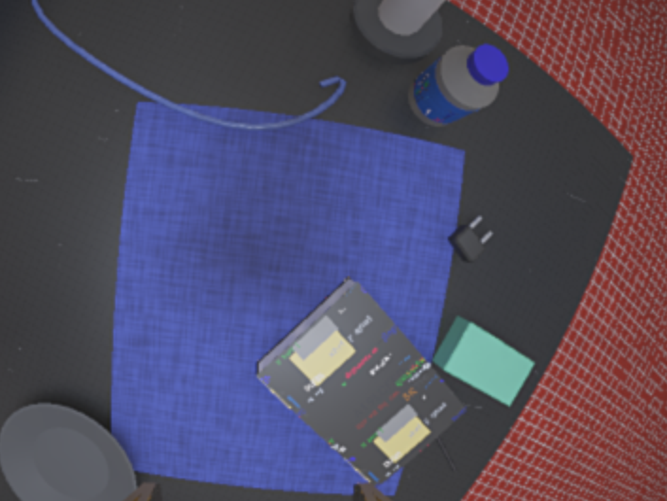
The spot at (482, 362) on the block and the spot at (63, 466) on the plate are 18 inches apart.
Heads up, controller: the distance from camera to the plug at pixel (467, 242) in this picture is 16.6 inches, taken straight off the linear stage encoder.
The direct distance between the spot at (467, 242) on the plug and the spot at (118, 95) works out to 15 inches.
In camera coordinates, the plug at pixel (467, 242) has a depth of 16.6 inches.
